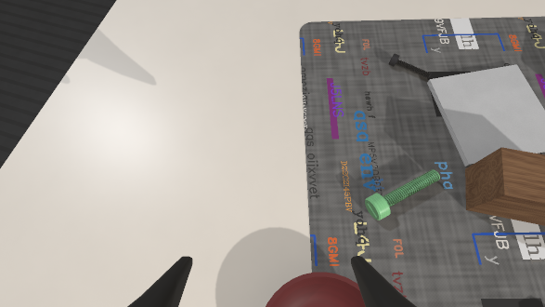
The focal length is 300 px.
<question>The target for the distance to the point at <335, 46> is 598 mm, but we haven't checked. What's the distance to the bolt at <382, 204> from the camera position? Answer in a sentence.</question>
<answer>The camera sees the bolt at <382, 204> at a depth of 228 mm.</answer>
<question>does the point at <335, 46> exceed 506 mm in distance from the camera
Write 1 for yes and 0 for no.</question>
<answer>0</answer>
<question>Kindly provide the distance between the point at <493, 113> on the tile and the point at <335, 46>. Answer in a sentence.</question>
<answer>A string stretched from the point at <493, 113> on the tile to the point at <335, 46> would measure 156 mm.</answer>
